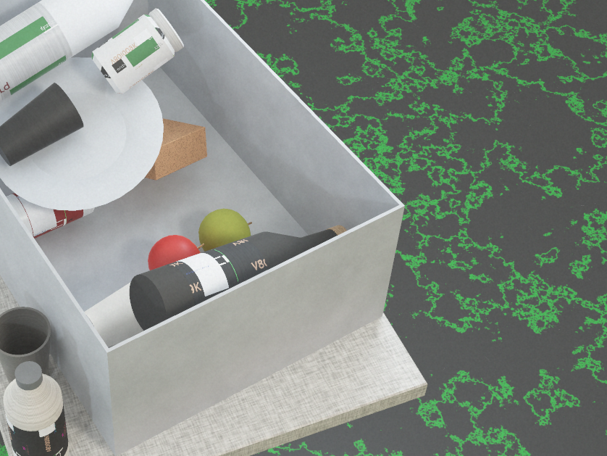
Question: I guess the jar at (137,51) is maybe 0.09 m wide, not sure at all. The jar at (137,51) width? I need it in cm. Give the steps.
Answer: Distance ~ 164.7 cm
Opposite edges: (122, 29), (152, 71)
Apparent span = sqrt((152 - 122)**2 + (71 - 29)**2) = 52 px
Focal length ~ 1220 px
Physical span = distance * apparent span / focal length = 164.7 * 52 / 1220 = 7.0 cm
